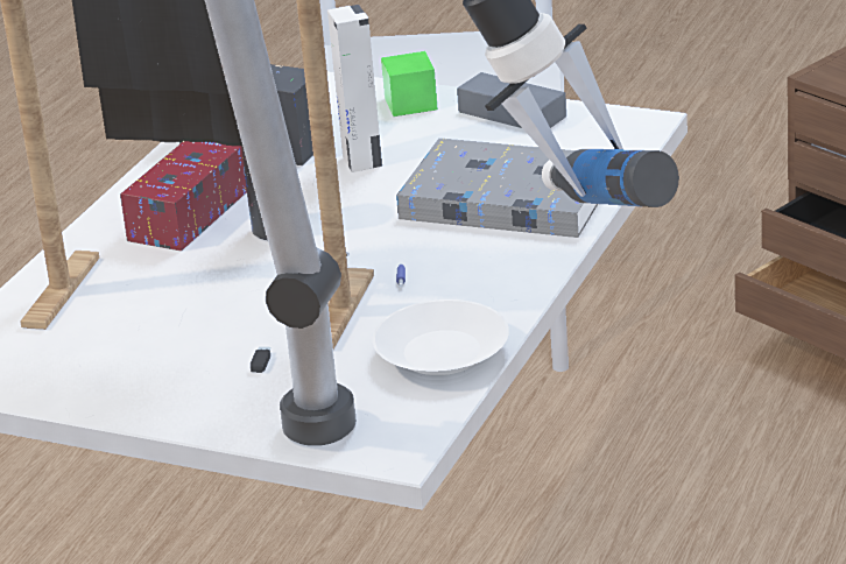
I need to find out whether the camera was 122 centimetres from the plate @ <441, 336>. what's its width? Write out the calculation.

Distance ≈ 257.5 cm
Endpoints: (373, 337), (507, 337)
Span in pixels = 507 − 373 = 134 px
Focal length ≈ 2420 px
True span = distance × span in pixels / focal length = 257.5 × 134 / 2420 = 14.3 cm
